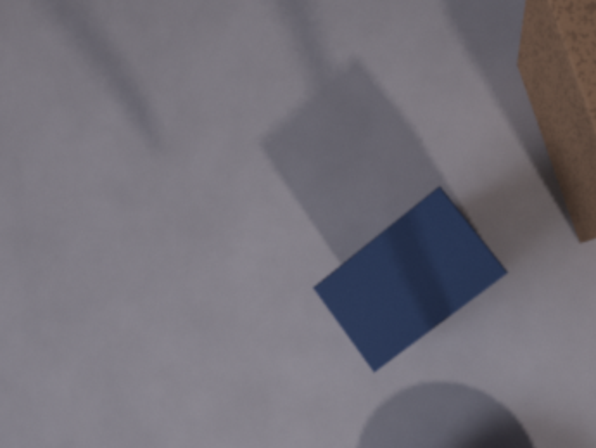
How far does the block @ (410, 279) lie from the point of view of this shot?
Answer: 20.5 centimetres
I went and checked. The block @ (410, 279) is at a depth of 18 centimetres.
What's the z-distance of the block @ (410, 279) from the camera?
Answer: 18 centimetres
